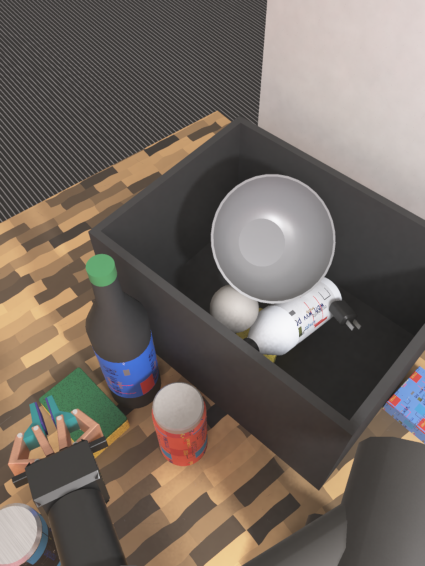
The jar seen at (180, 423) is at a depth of 0.64 m.
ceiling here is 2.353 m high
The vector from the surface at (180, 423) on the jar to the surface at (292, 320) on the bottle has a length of 0.212 m.
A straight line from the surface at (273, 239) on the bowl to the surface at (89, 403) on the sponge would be 0.344 m long.
